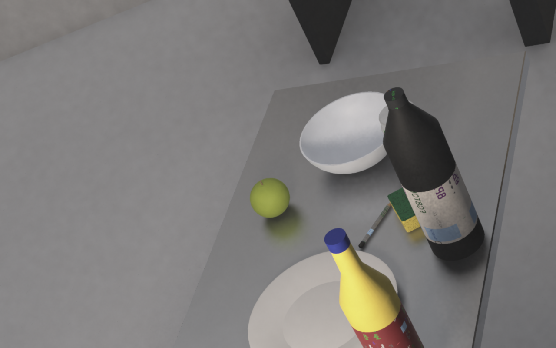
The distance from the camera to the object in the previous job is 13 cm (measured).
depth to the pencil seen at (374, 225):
191 cm
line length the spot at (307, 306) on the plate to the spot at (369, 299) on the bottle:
34 cm
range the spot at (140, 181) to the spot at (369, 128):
141 cm
